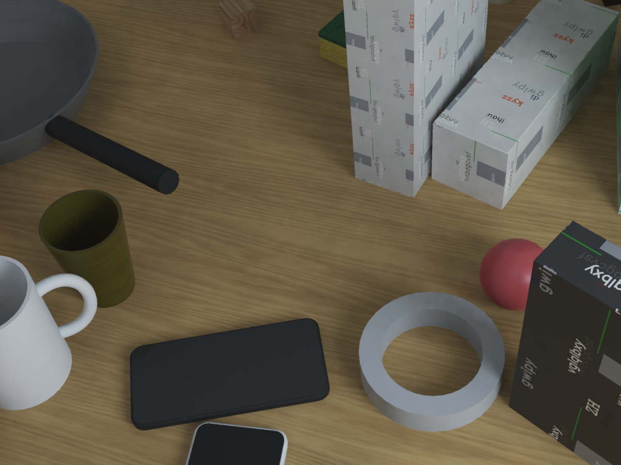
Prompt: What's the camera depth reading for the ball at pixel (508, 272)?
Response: 69 centimetres

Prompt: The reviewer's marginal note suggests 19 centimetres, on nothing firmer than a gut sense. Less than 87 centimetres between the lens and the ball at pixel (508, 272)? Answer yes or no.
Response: yes

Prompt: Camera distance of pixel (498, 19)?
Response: 96 centimetres

